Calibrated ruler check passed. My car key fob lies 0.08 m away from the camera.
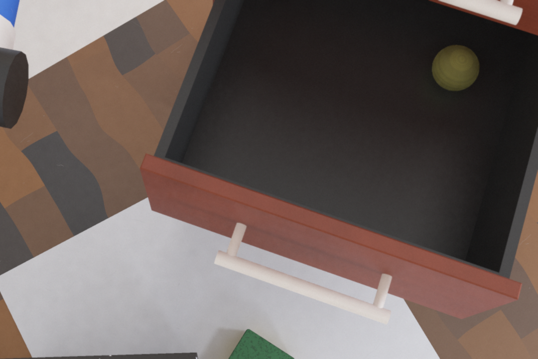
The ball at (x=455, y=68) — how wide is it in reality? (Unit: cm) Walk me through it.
Distance from the camera ~ 71.2 cm
Edge pixels: (439, 84), (472, 51)
Size in the image = sqrt((472 - 439)**2 + (84 - 51)**2) = 47 px
Focal length ~ 830 px
Actual size = distance from the camera * size in the image / focal length = 71.2 * 47 / 830 = 4.0 cm
